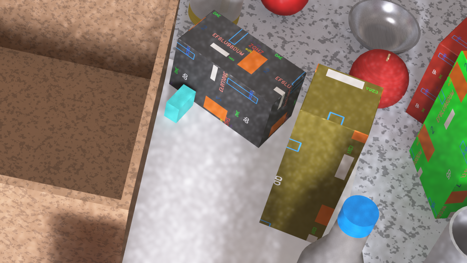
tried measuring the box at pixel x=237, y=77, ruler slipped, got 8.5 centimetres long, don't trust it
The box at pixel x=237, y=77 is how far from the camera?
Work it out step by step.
Physical size ≈ 15.6 cm
Edge pixels: (180, 37), (290, 116)
Size in the image = √((290 - 180)² + (116 - 37)²) = 135 px
Focal length ≈ 1010 px
Distance from the camera = focal length × physical size / size in the image = 1010 × 15.6 / 135 = 116.7 cm
